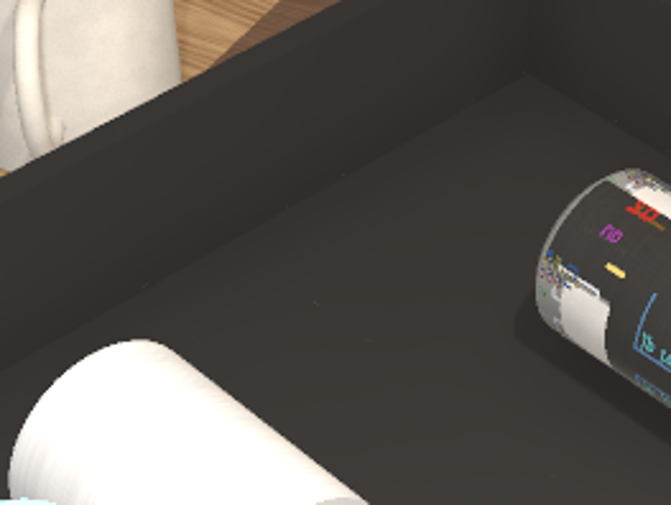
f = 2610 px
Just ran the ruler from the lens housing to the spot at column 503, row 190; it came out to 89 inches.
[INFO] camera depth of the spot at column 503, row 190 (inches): 89
